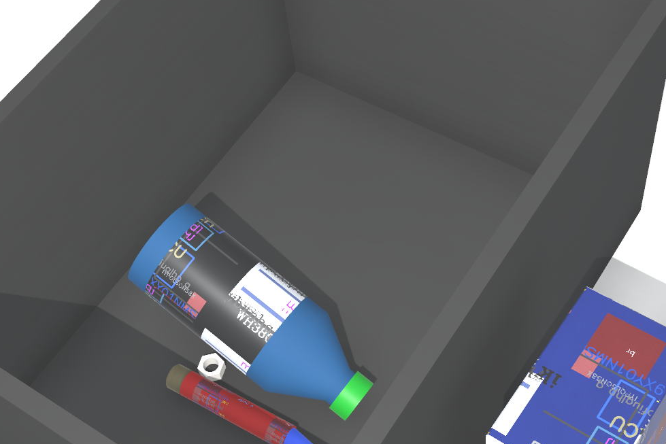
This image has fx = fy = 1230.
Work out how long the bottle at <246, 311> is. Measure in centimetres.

About 16.9cm

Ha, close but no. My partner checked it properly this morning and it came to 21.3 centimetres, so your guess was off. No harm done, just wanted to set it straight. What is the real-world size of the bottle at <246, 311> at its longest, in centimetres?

21.3cm

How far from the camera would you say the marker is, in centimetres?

About 100.2cm

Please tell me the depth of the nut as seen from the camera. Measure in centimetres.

About 105.3cm

